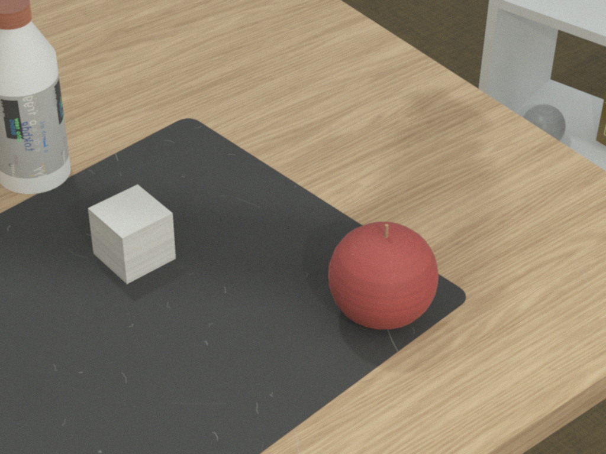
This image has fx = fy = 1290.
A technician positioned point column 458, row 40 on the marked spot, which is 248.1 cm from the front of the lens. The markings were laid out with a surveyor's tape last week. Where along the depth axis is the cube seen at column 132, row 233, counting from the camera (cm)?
89.5cm from the camera.
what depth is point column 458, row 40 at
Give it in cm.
248.1cm, as you mentioned.
